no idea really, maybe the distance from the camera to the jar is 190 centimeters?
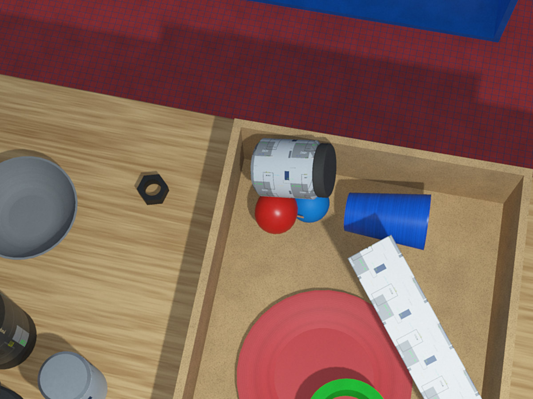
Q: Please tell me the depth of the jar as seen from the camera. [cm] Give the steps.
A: True span ≈ 7.5 cm
Endpoints: (291, 198), (295, 140)
Span in the image = sqrt((295 - 291)^2 + (198 - 140)^2) = 58 px
Focal length ≈ 920 px
Distance = focal length * true span / span in the image = 920 * 7.5 / 58 = 119.0 cm
